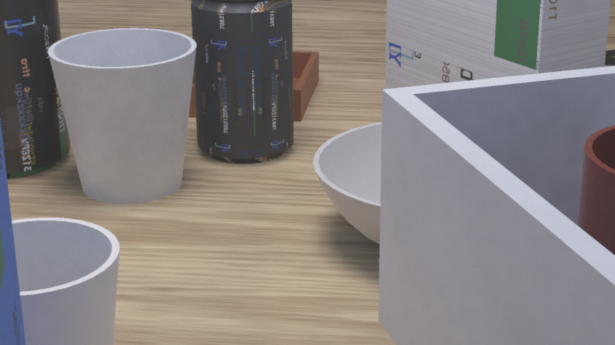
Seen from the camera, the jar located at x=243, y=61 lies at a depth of 750 mm.
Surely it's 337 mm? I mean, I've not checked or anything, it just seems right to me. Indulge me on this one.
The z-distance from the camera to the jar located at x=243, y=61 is 750 mm.
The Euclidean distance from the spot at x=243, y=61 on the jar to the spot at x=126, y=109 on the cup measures 94 mm.
